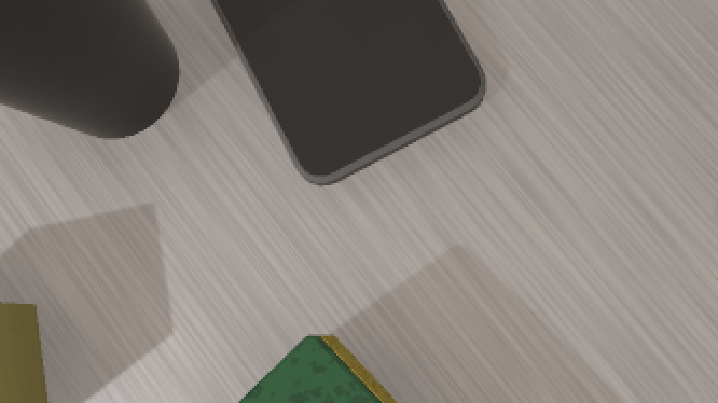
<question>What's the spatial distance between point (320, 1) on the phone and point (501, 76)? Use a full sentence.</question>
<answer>The Euclidean distance from point (320, 1) on the phone to point (501, 76) measures 2.7 in.</answer>
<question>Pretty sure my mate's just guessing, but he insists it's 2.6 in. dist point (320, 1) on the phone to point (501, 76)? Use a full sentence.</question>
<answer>In the real scene, point (320, 1) on the phone and point (501, 76) are separated by 2.7 in, point to point.</answer>
